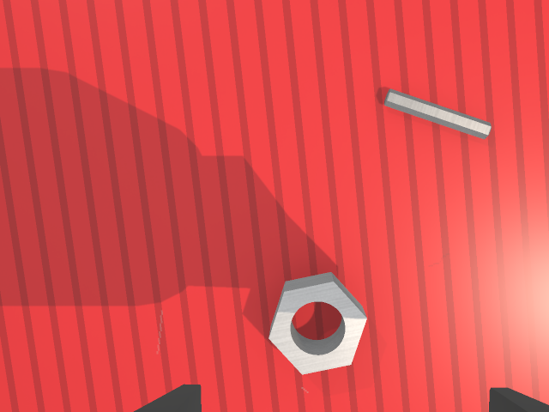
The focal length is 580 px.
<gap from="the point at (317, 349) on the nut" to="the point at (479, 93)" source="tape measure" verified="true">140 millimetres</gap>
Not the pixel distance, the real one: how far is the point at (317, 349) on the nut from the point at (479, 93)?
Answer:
140 millimetres, going by the figure you gave.
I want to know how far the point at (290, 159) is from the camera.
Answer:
It's 271 millimetres away.
